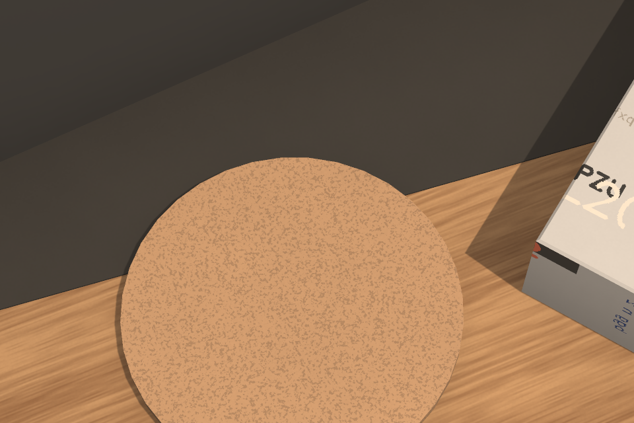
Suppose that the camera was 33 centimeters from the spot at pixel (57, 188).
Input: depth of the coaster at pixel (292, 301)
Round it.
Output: roughly 31 centimeters
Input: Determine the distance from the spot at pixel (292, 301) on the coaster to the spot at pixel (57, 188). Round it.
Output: roughly 6 centimeters
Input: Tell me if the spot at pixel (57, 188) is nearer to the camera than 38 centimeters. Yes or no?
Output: yes
